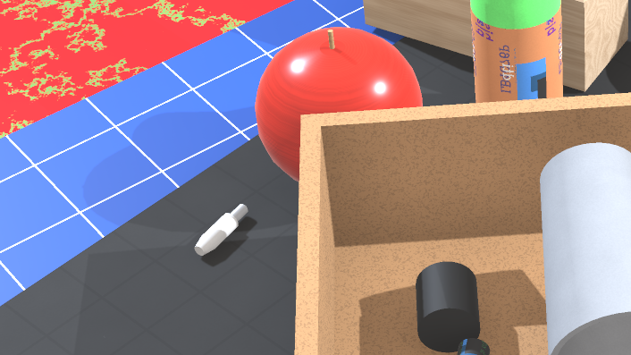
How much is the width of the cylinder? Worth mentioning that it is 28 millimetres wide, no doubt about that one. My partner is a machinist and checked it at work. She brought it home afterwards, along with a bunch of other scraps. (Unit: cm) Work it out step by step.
True span ~ 2.8 cm (your figure)
There's nothing to calculate: the width is 2.8 cm.
